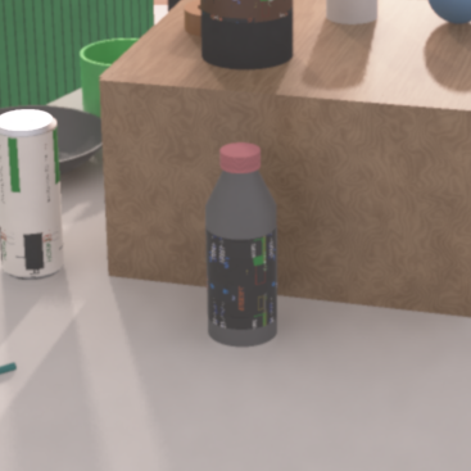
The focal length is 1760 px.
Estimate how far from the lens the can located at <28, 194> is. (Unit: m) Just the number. 1.4
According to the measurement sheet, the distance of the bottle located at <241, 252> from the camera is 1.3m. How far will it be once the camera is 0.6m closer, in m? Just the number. 0.7
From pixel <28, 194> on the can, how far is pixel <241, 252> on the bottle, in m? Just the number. 0.2
